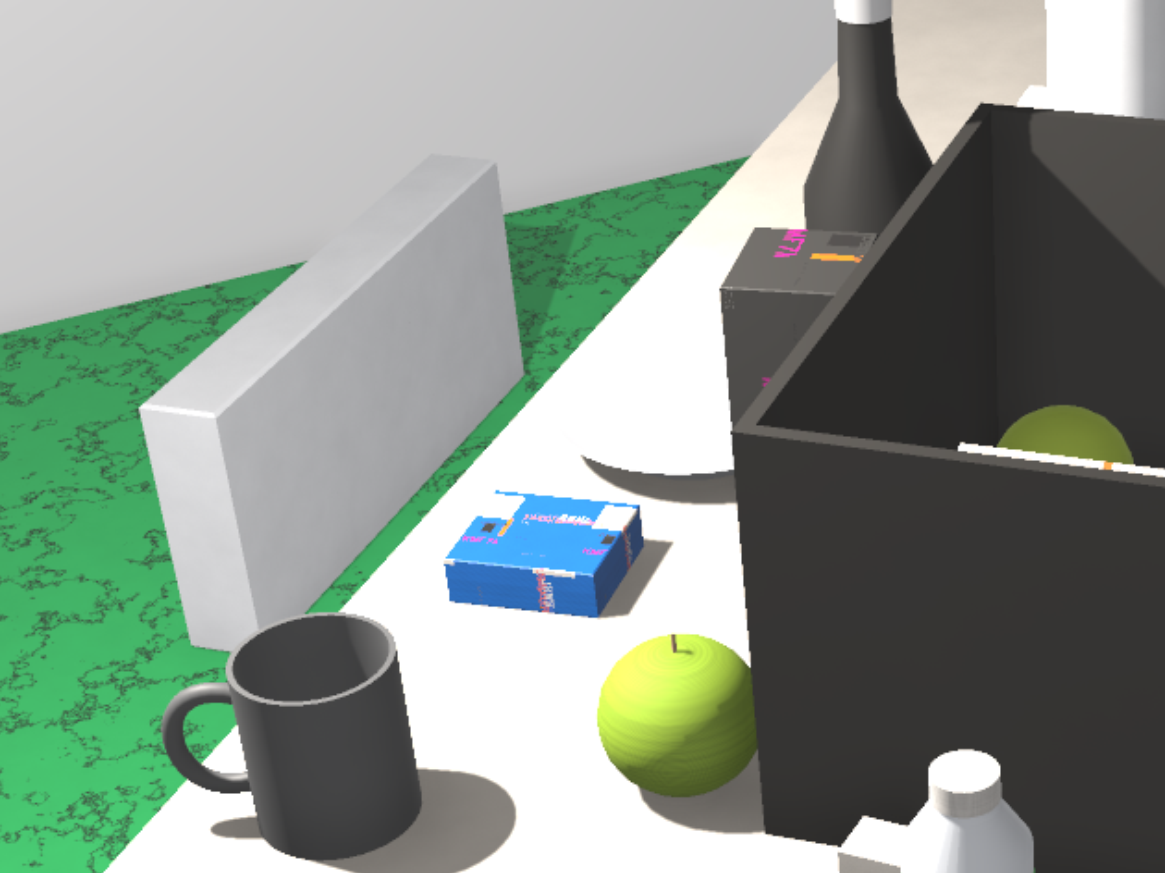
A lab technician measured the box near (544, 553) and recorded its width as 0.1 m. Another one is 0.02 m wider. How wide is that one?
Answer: 0.12 m
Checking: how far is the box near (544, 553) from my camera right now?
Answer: 1.5 m
